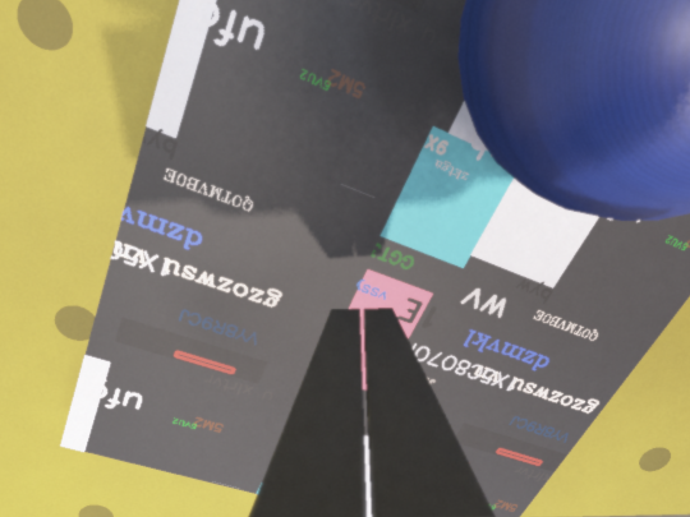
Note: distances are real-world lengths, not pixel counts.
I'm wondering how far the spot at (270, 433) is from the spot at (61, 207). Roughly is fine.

8 cm.

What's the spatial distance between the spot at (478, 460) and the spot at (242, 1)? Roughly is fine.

14 cm.

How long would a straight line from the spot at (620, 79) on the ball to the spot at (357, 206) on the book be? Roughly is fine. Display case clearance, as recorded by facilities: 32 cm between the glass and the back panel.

7 cm.

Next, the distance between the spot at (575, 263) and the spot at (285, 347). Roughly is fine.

8 cm.

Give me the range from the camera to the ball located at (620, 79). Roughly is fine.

6 cm.

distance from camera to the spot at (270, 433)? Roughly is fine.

14 cm.

